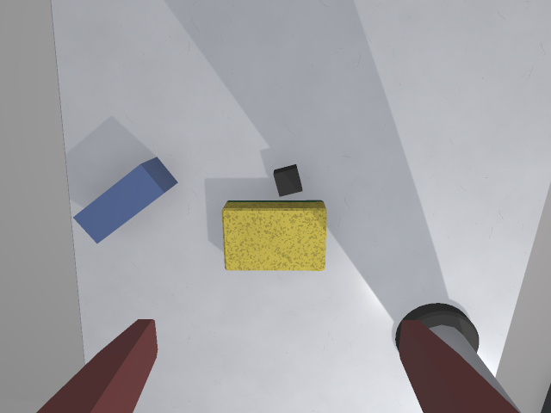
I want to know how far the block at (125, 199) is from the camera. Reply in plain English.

It's 353 millimeters away.

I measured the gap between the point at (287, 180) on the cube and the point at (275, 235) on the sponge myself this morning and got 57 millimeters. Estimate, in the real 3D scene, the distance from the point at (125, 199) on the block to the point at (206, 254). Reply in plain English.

Straight line: 109 millimeters.

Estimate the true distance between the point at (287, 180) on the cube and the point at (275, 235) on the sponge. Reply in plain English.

The stated value is 57 millimeters.

